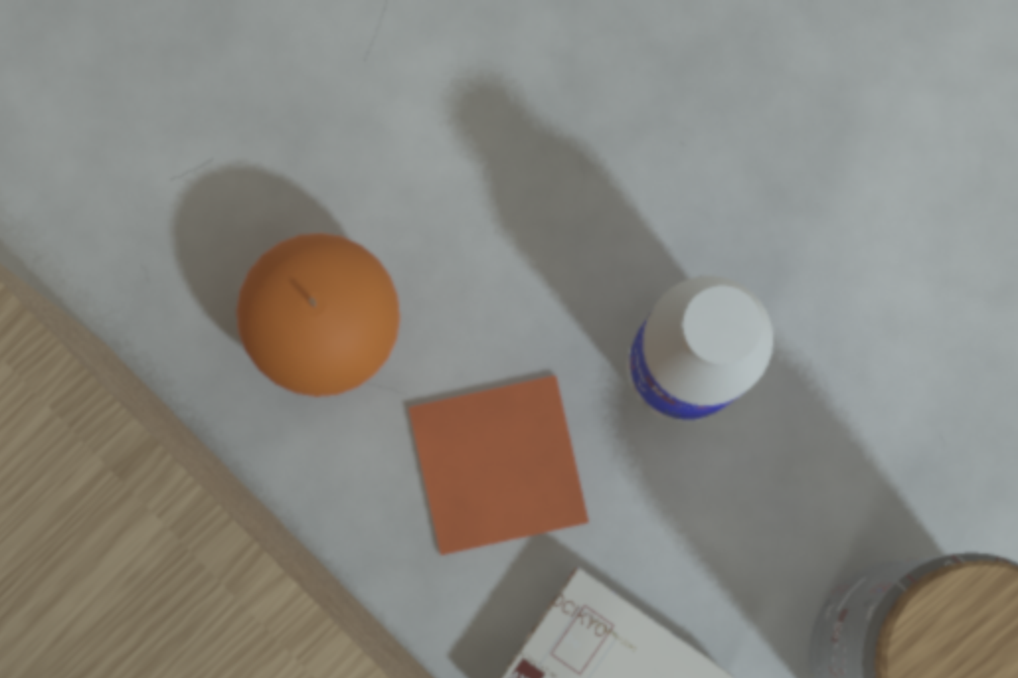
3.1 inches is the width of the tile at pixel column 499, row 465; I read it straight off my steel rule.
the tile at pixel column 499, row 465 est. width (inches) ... 3.1
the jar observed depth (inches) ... 37
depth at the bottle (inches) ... 37.9
